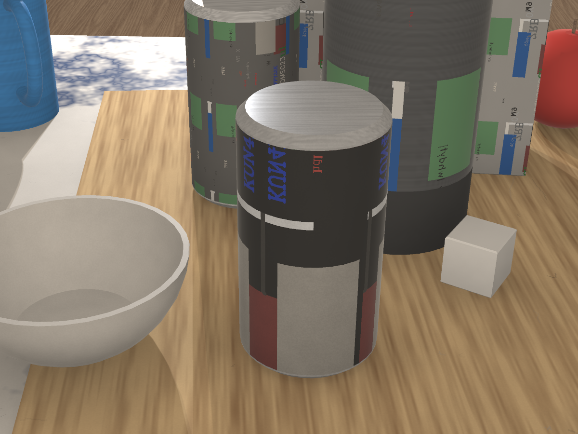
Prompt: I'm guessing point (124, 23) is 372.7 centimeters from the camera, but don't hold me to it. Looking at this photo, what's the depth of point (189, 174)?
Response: about 60 centimeters

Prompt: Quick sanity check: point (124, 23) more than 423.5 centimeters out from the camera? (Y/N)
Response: N

